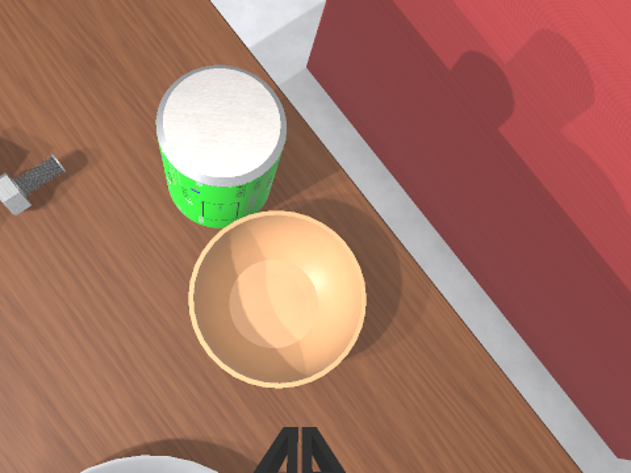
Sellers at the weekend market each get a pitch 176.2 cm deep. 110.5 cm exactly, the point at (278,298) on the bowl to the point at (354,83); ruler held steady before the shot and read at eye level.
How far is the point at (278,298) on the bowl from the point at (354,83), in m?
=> 1.105 m
